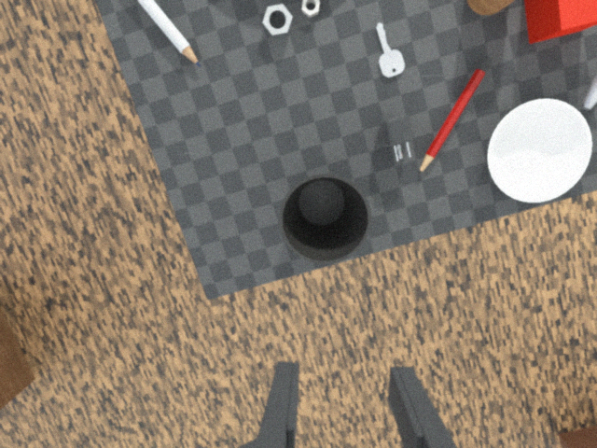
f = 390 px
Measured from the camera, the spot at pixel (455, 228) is 43 centimetres away.
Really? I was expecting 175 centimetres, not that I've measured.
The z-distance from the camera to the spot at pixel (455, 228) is 43 centimetres.
